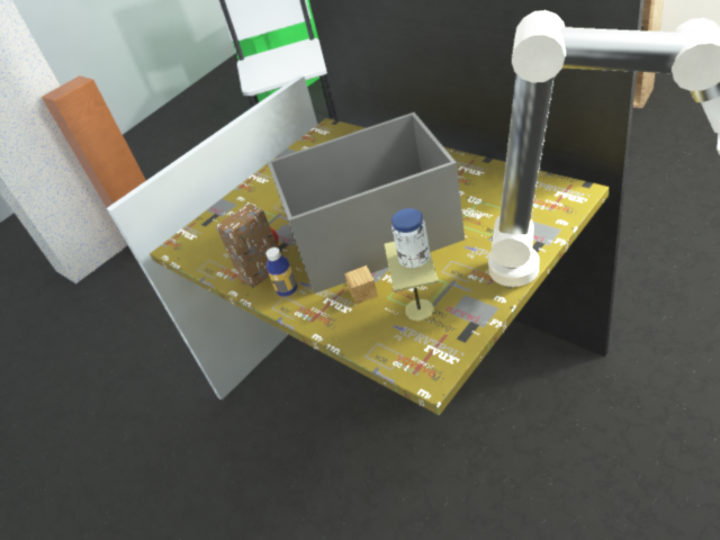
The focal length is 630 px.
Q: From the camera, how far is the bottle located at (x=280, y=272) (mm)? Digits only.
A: 1421
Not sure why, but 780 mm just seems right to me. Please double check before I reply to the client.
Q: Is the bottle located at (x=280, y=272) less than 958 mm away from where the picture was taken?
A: no
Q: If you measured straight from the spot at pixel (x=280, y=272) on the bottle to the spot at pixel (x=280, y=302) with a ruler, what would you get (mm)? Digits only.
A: 79
